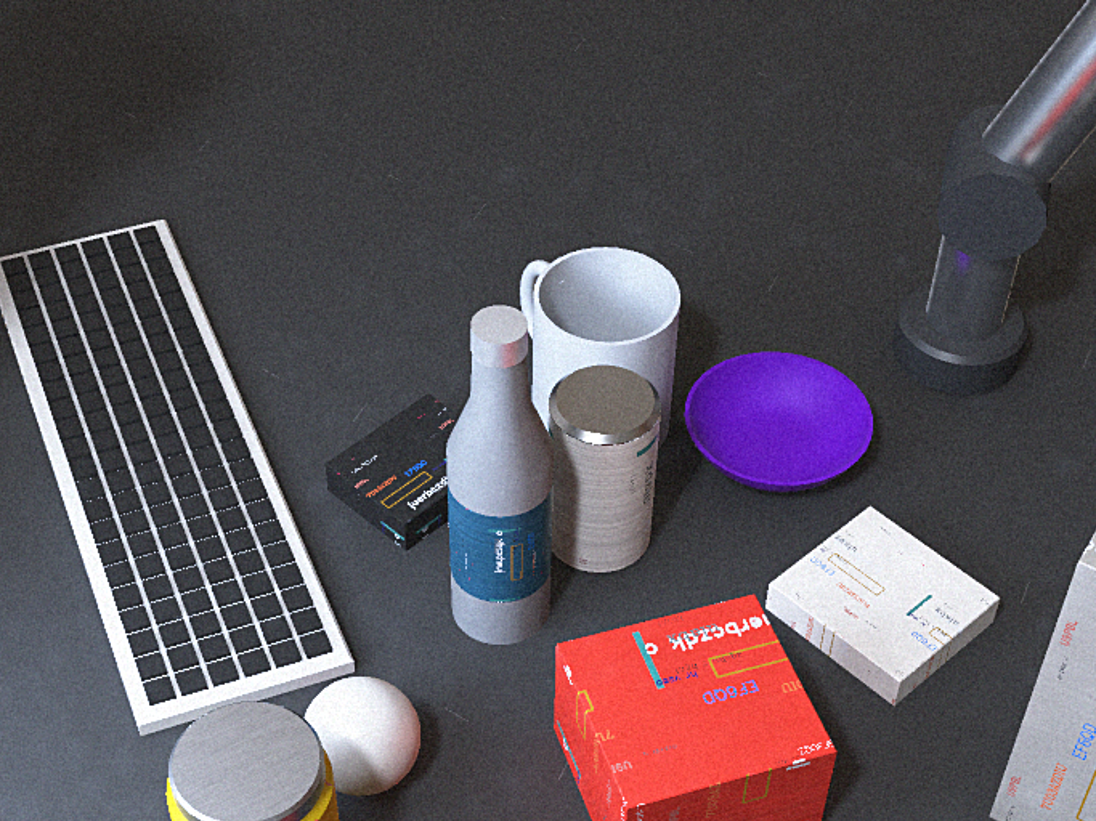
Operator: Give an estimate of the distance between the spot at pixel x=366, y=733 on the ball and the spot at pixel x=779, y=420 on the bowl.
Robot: 39.6 centimeters
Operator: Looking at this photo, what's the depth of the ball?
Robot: 104.7 centimeters
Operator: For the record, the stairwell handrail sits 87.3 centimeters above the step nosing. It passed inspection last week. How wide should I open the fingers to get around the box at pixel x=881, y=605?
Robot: 10.7 centimeters
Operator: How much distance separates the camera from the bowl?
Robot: 128.3 centimeters
